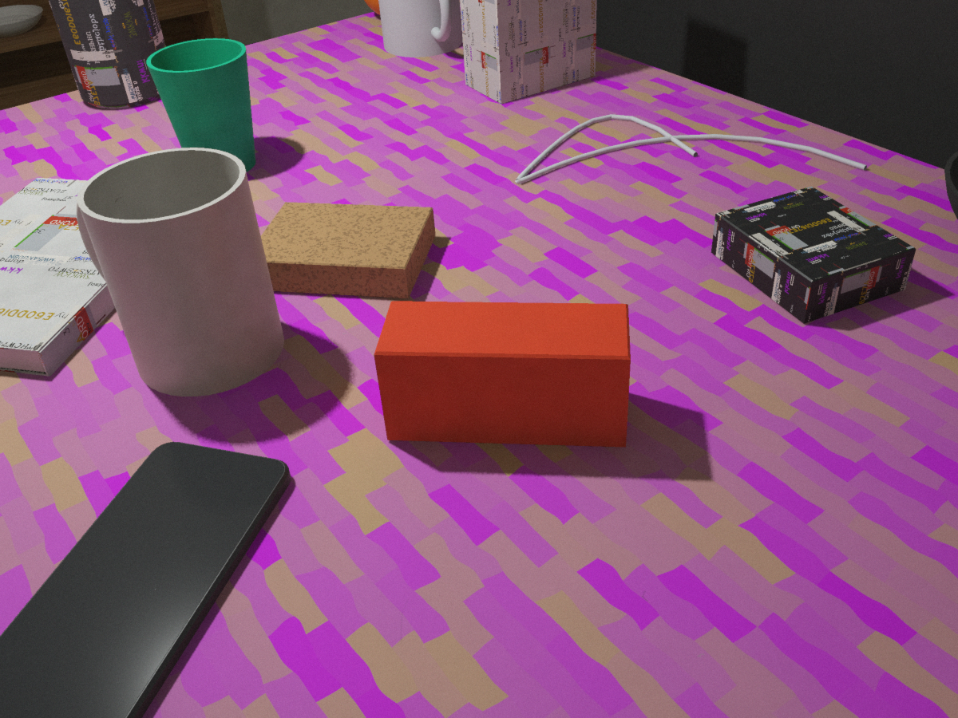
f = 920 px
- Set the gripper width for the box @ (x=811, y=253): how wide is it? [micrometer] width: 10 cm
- 10 cm
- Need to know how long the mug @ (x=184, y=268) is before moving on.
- about 13.1 cm
